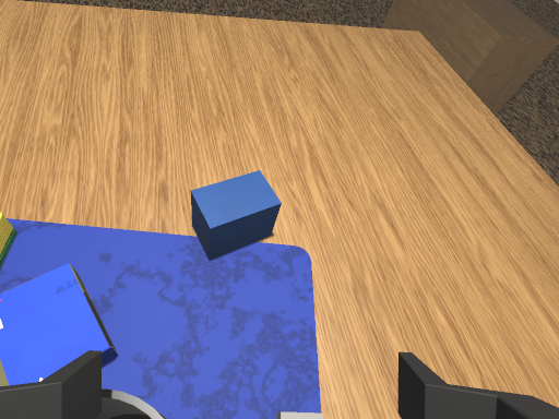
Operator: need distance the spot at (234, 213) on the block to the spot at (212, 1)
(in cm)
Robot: About 245.5 cm apart.
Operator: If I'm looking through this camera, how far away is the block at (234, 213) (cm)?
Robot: Approximately 25.1 cm.
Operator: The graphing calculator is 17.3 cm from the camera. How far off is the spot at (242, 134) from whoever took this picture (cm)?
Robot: Roughly 37.8 cm.
